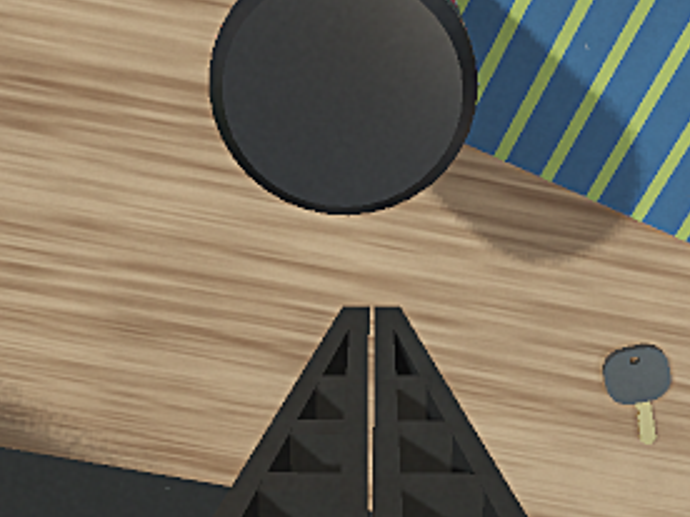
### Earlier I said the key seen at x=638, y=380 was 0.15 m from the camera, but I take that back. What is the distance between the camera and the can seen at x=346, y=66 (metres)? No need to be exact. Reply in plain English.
0.23 m, roughly.

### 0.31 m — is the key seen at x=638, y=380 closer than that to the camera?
Nope

